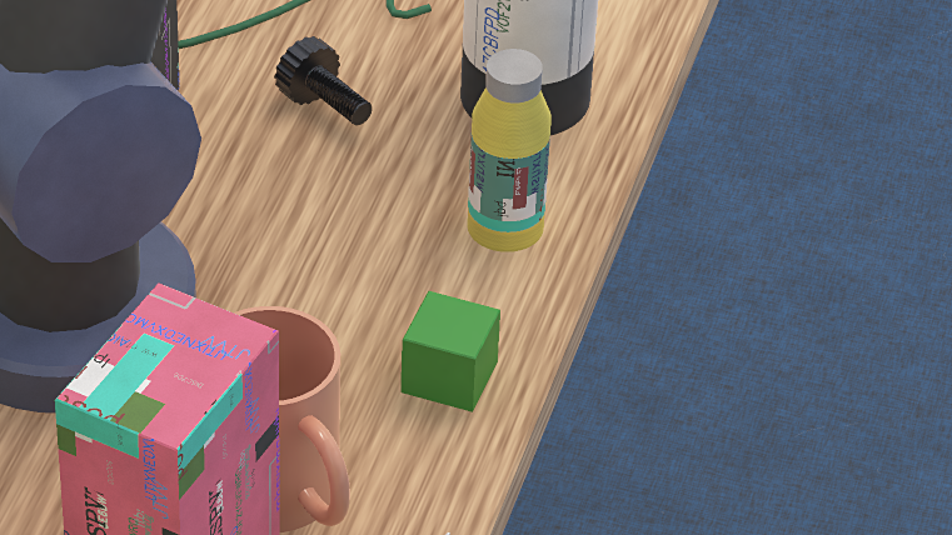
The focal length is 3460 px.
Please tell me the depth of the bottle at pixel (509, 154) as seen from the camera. 1.87 meters
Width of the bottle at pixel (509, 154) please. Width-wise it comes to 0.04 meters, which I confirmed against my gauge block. 0.04 meters
